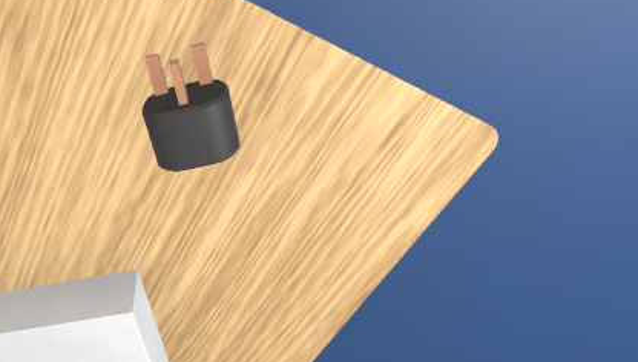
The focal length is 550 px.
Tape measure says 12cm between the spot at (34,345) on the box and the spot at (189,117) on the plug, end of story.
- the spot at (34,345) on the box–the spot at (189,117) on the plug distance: 12cm
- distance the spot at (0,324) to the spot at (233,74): 14cm
